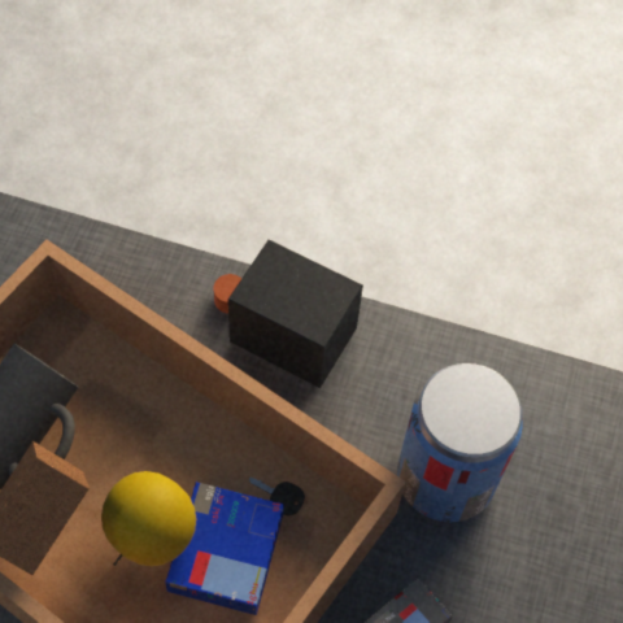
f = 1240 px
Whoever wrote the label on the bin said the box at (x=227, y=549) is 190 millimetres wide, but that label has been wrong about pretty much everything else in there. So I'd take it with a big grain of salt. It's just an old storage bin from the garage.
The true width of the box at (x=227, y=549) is 65 millimetres.
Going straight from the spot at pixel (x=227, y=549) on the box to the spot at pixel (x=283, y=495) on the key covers 77 millimetres.
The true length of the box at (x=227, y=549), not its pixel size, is 92 millimetres.
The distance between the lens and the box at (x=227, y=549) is 1010 millimetres.
